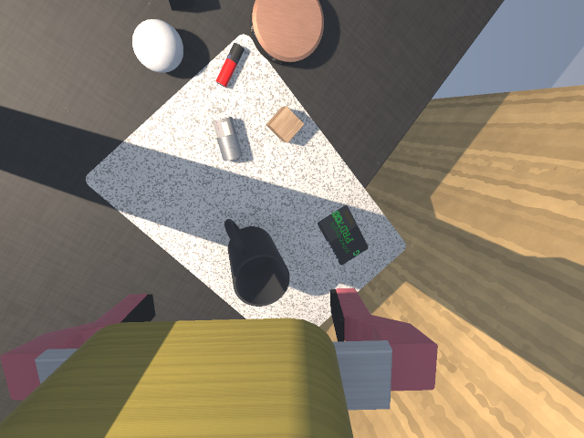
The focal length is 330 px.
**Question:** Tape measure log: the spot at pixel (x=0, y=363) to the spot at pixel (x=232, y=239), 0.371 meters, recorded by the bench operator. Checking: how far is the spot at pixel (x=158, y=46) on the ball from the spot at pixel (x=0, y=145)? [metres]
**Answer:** 0.218 meters

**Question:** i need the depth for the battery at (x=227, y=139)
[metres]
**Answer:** 0.402 meters.

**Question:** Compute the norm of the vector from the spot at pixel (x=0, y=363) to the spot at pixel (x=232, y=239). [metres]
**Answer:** You said it's 0.371 meters.

